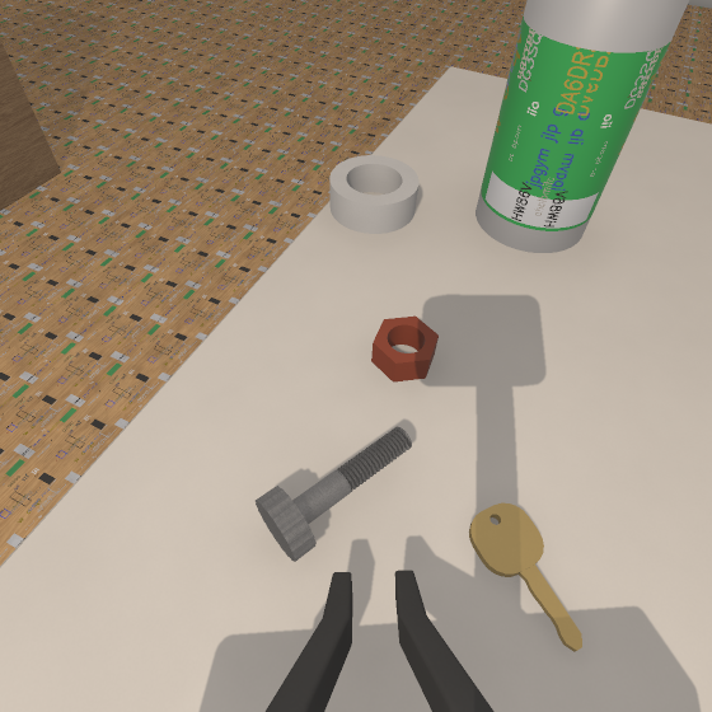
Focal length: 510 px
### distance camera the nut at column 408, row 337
About 236 millimeters

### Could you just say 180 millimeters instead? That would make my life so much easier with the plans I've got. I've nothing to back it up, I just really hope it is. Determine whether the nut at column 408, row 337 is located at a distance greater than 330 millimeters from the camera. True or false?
False

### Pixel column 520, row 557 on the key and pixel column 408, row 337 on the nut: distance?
About 103 millimeters

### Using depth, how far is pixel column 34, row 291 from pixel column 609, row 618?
About 1778 millimeters

